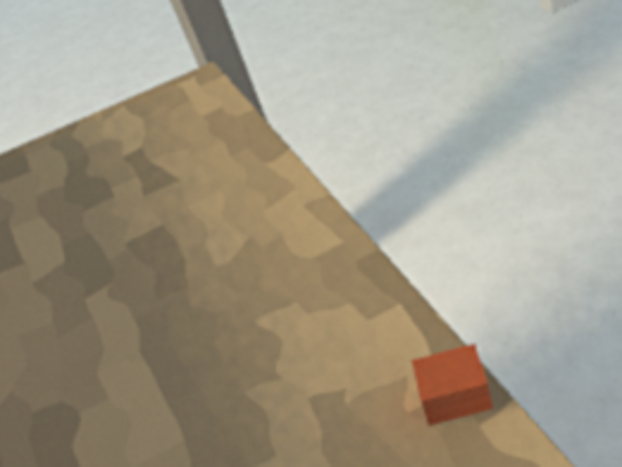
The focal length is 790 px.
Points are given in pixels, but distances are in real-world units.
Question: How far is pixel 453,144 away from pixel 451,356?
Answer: About 176.4 centimetres

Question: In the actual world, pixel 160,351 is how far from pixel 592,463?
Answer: About 97.2 centimetres

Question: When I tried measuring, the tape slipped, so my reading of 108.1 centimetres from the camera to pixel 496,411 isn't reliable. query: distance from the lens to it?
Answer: About 52.6 centimetres

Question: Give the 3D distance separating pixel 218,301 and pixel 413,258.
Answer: About 126.2 centimetres

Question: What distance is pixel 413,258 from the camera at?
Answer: About 192.4 centimetres

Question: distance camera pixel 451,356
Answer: About 54 centimetres

